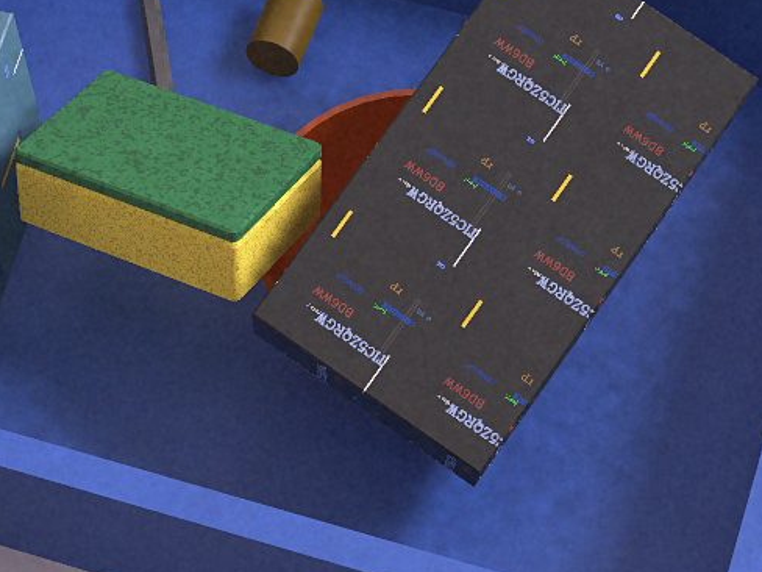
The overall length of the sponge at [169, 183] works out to 10.8 centimetres.
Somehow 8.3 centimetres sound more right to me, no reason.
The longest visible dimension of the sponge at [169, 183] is 10.8 centimetres.
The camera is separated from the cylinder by 95.2 centimetres.
